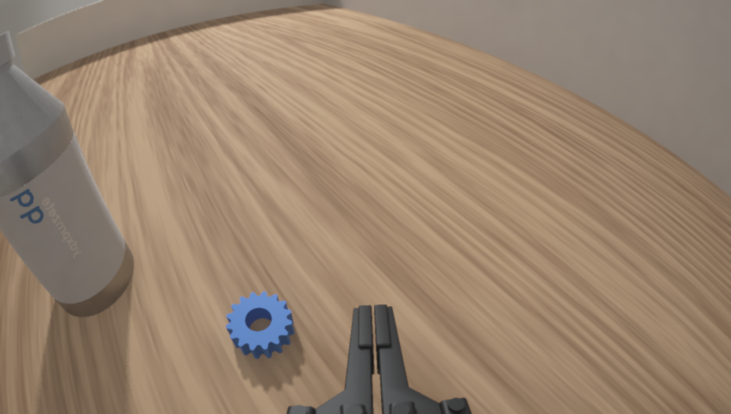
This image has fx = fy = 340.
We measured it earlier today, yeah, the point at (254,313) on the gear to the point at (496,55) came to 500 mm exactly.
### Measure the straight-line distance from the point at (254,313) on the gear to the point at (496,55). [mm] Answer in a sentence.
The segment joining the point at (254,313) on the gear and the point at (496,55) has a length of 500 mm.

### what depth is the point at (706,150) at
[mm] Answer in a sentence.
Seen from the camera, the point at (706,150) lies at a depth of 258 mm.

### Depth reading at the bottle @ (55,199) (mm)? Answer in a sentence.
In camera coordinates, the bottle @ (55,199) has a depth of 89 mm.

